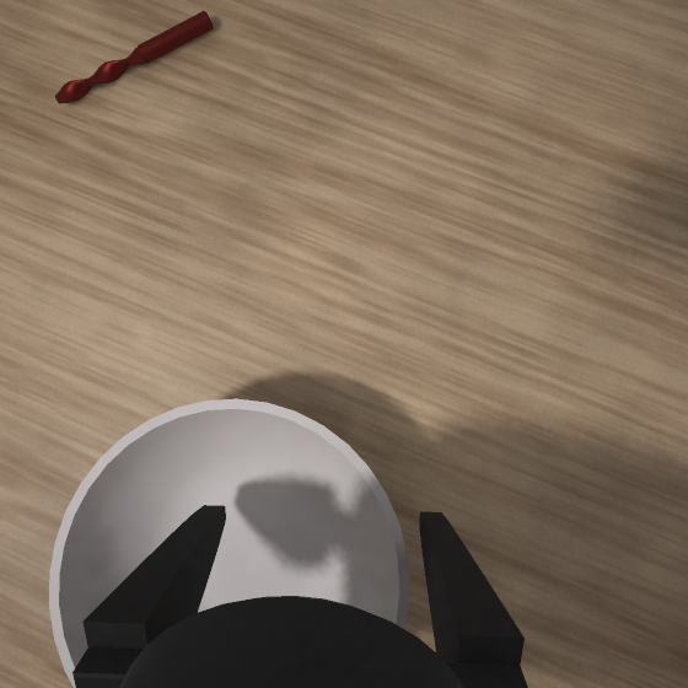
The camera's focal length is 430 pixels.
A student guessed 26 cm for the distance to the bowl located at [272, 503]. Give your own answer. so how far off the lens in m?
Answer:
roughly 0.155 metres
